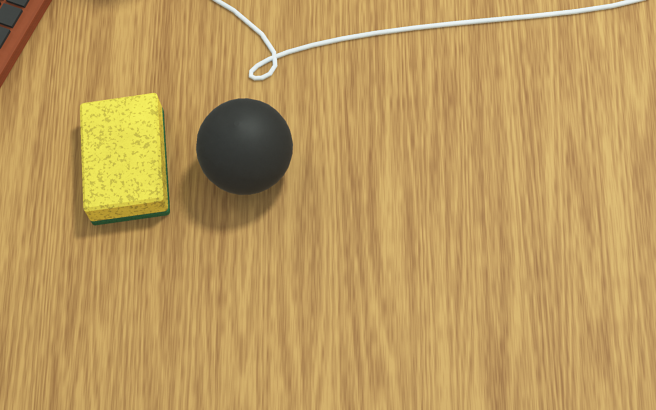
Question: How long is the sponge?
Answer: 89 mm.

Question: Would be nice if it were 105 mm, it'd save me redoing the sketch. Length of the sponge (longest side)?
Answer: 89 mm.

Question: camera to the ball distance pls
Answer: 1020 mm.

